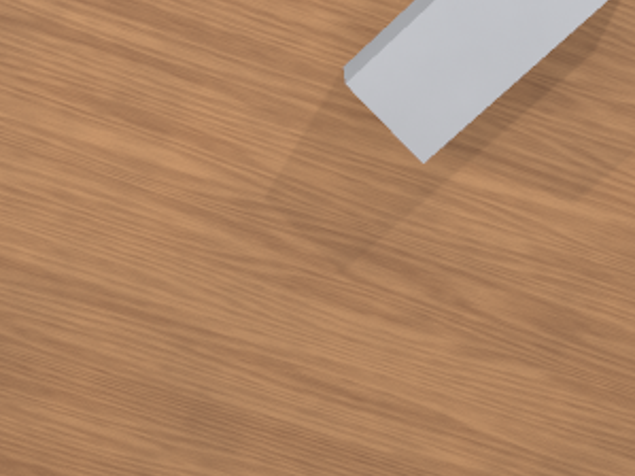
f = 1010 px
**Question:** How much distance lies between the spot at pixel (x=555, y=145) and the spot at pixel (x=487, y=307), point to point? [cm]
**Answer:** roughly 7.5 cm

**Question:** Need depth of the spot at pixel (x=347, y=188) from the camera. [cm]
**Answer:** roughly 41.5 cm

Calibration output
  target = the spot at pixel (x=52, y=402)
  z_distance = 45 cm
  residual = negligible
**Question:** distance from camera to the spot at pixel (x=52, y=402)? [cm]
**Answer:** 45 cm

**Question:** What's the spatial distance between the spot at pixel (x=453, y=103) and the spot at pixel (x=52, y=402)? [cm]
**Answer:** roughly 22.3 cm

